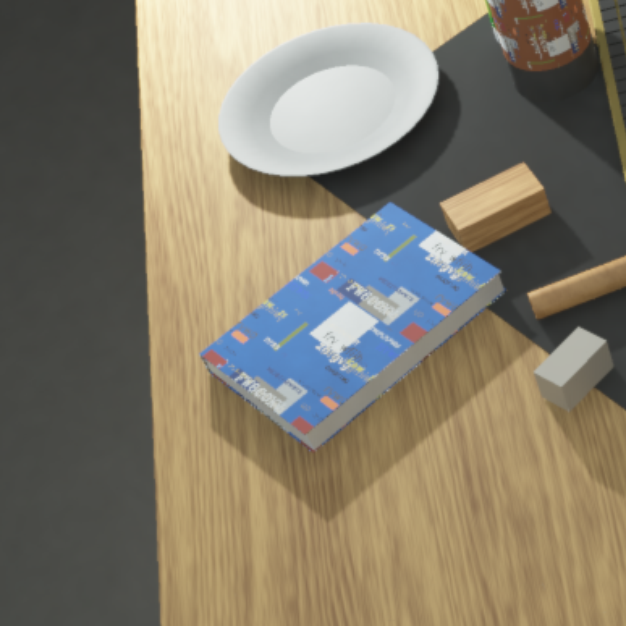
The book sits 5.8 ft from the camera.
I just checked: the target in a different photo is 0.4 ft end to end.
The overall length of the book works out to 0.8 ft.
